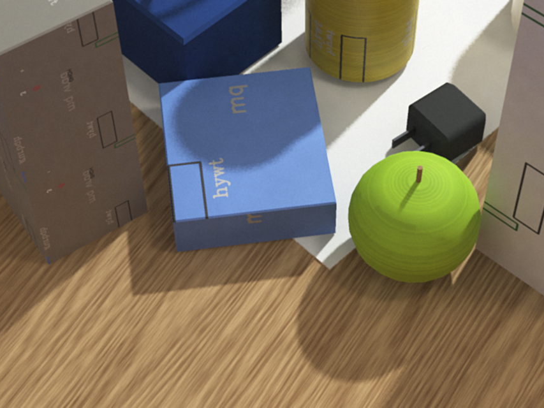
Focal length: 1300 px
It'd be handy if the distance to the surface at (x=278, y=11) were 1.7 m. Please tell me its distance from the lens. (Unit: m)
0.707

